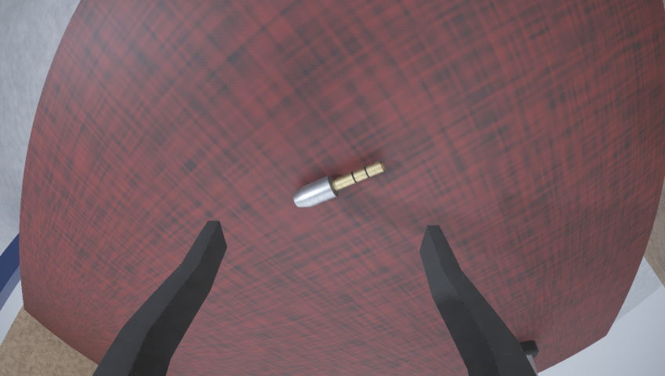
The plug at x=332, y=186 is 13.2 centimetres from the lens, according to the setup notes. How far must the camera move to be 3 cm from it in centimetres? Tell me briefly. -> Going by the figure you gave, it's 10.2 cm.
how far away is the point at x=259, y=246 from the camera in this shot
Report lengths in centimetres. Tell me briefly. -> It's 16.7 cm away.
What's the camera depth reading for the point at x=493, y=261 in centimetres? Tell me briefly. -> 17.3 cm from the camera.
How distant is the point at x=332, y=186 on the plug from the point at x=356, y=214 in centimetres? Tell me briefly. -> I get 2.7 cm.
